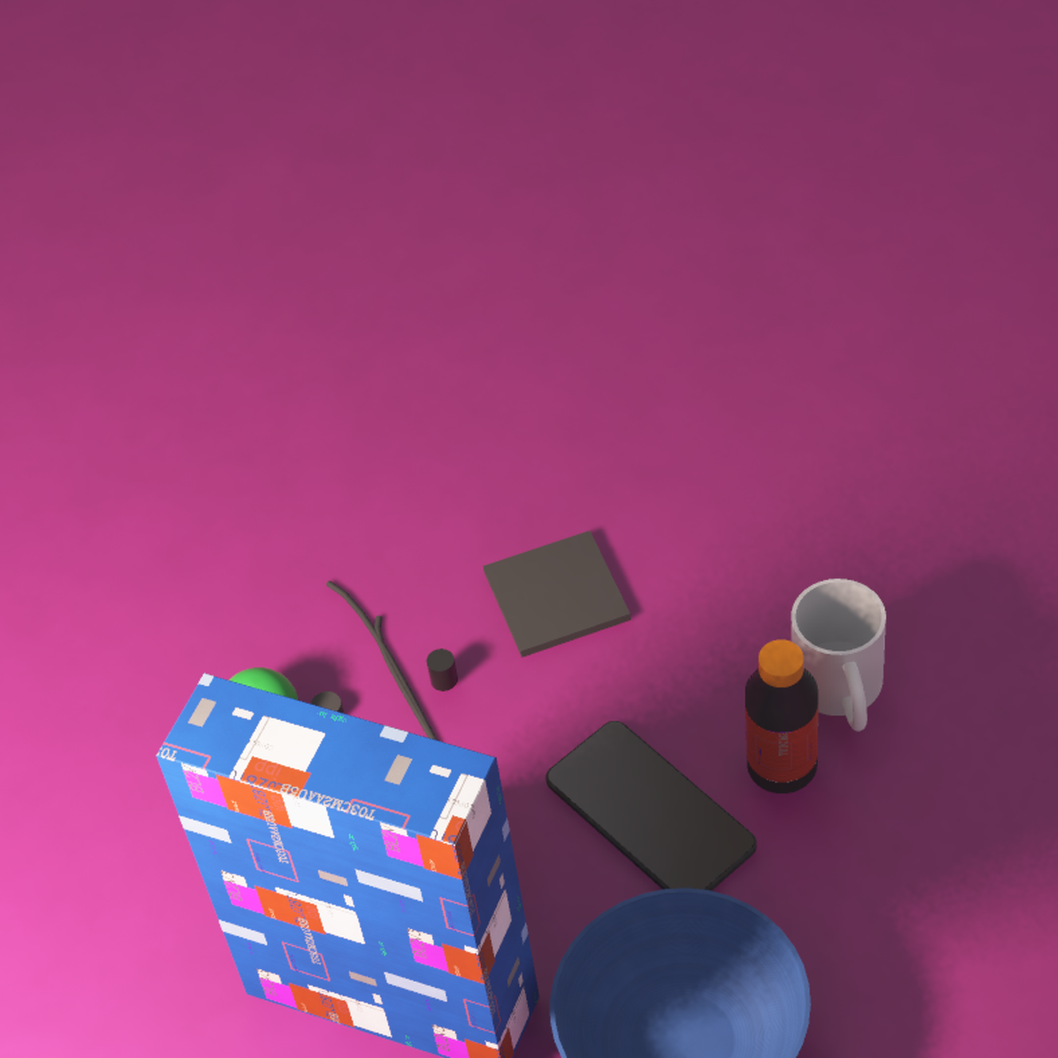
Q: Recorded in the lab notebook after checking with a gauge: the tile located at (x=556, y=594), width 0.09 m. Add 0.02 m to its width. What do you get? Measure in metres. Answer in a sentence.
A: It works out to 0.11 m.
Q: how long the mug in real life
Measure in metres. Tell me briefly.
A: 0.1 m.
